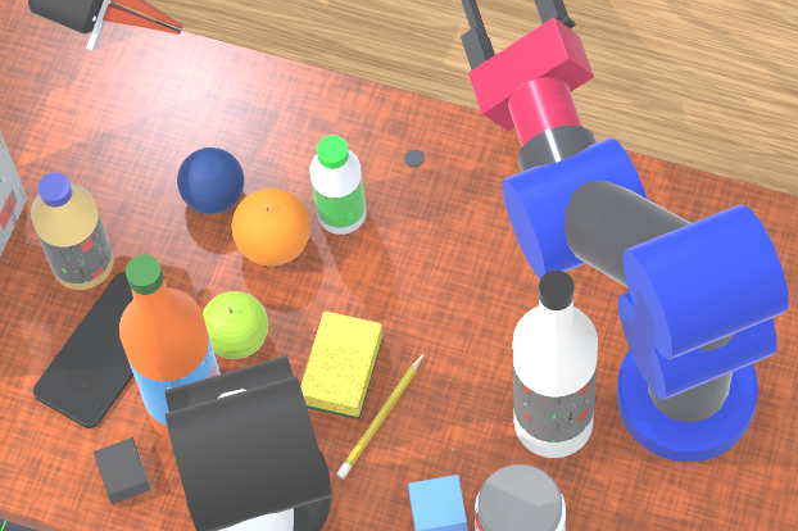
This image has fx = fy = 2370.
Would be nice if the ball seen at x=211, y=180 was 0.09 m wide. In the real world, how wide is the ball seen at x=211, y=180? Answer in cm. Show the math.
Depth ≈ 234.1 cm
Opposite edges: (177, 180), (243, 180)
Size in the image = 243 - 177 = 66 px
True size = depth × size in the image / focal length = 234.1 × 66 / 2370 = 6.5 cm
